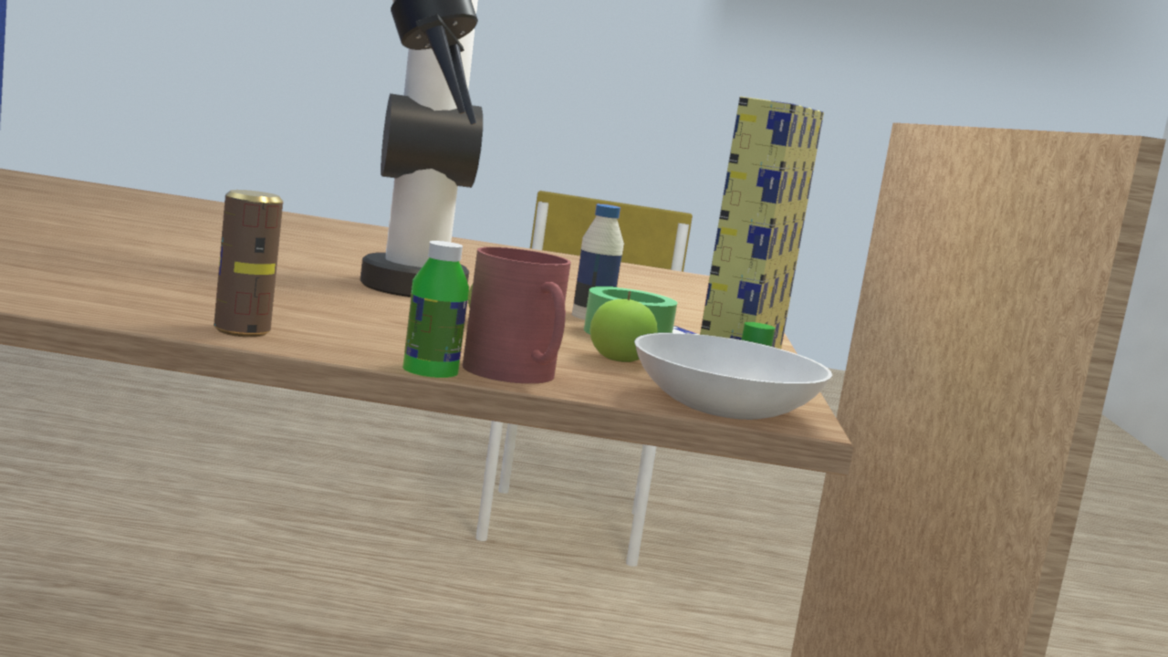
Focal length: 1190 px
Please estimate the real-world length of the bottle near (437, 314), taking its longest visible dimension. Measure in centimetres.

12.2cm

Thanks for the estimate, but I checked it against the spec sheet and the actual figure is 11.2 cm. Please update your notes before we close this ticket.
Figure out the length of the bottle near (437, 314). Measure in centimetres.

11.2cm

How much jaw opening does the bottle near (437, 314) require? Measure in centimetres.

4.7cm

